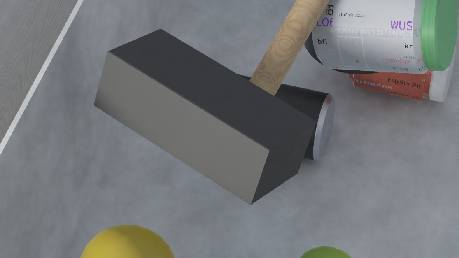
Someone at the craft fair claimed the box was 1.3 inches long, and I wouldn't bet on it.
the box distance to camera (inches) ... 40.8
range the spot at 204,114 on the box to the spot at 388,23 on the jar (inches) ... 7.7
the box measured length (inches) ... 7.2
